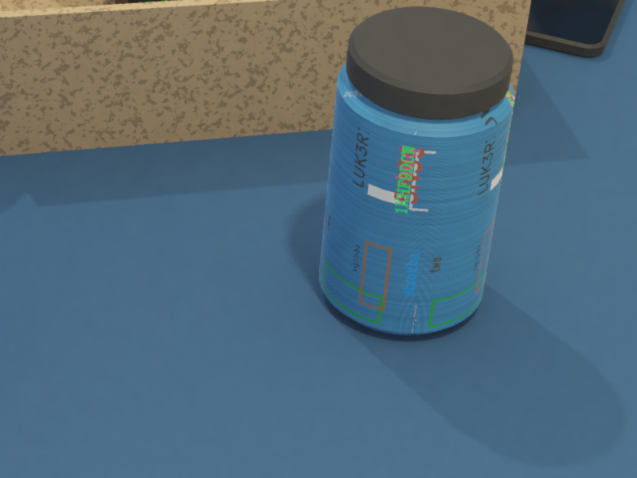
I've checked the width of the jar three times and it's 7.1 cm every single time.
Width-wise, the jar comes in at 7.1 cm.
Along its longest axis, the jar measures 13.7 cm.
